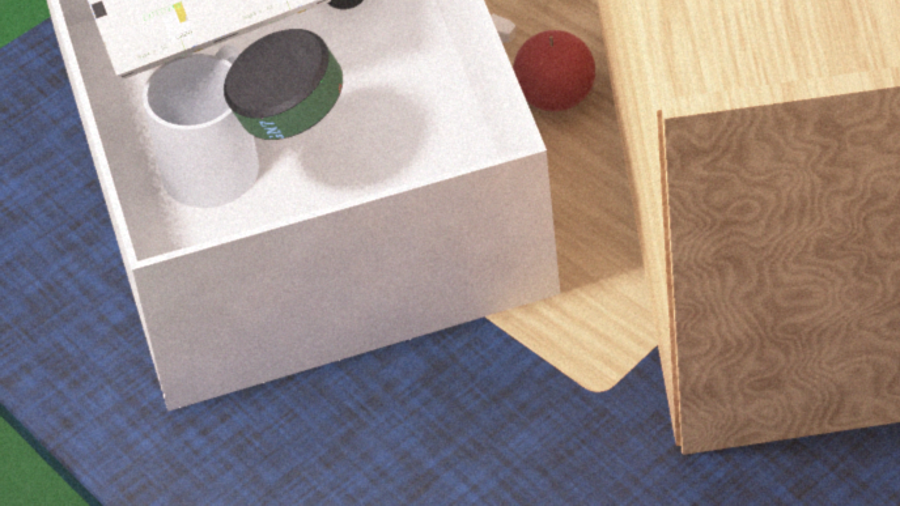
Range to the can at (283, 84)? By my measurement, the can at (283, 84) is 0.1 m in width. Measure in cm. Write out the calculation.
True size = 10.0 cm, as given
Edge pixels: (235, 116), (331, 52)
Size in the image = √((331 − 235)² + (116 − 52)²) = 115 px
Focal length ≈ 3280 px
Distance = focal length × true size / size in the image = 3280 × 10.0 / 115 = 285.2 cm
